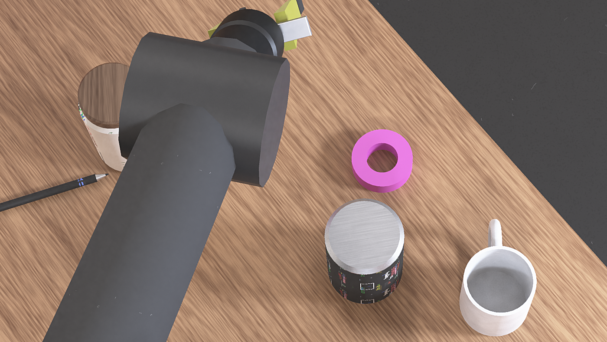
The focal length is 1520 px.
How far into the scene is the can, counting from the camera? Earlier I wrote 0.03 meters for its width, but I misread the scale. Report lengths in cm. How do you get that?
Actual size: about 7.1 cm
Edge pixels: (326, 254), (403, 248)
Apparent size = sqrt((403 - 326)^2 + (254 - 248)^2) = 77 px
Depth = focal length * actual size / apparent size = 1520 * 7.1 / 77 = 140.2 cm
